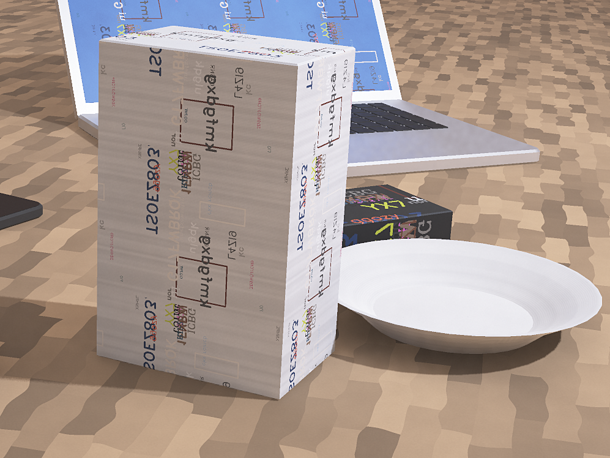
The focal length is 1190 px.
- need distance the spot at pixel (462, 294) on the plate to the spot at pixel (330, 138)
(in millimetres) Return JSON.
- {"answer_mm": 170}
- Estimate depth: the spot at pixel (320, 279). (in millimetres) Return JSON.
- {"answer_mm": 546}
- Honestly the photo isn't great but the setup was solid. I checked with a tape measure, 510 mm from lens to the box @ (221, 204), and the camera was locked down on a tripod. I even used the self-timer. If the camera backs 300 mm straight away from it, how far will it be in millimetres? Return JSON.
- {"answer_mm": 810}
